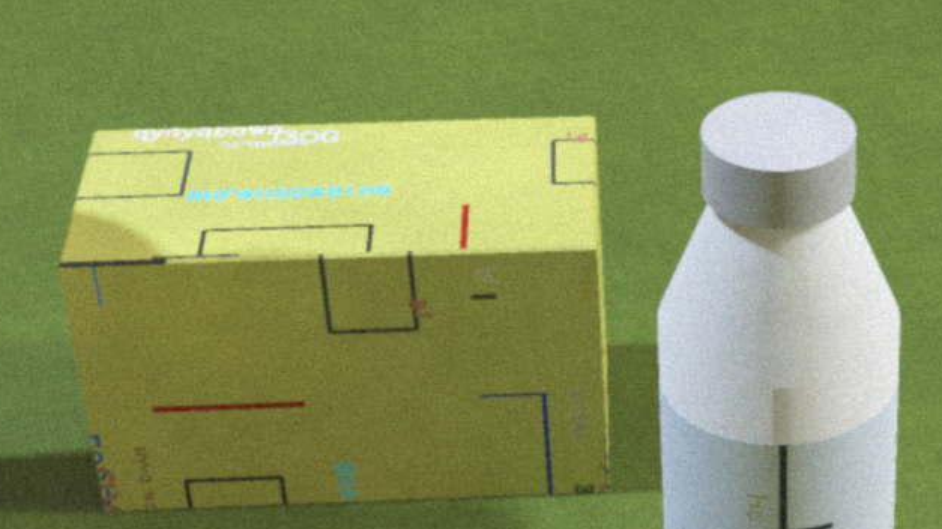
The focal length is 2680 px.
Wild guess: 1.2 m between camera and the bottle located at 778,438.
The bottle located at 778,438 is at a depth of 0.53 m.
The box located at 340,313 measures 0.12 m across.
